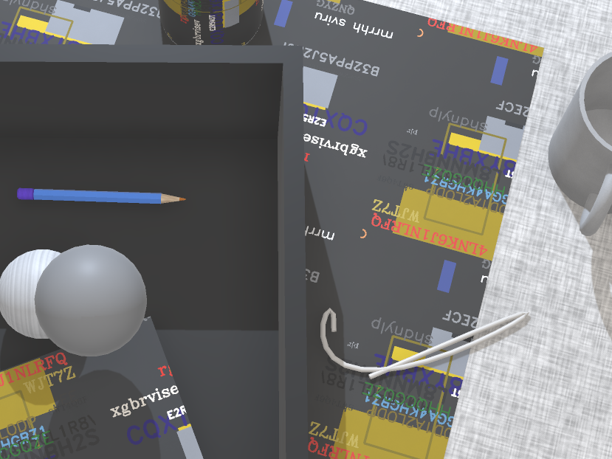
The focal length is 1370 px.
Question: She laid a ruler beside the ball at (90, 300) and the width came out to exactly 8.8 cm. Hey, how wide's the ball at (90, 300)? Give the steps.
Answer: True size: about 8.8 cm (from the question)
So the width is 8.8 cm.
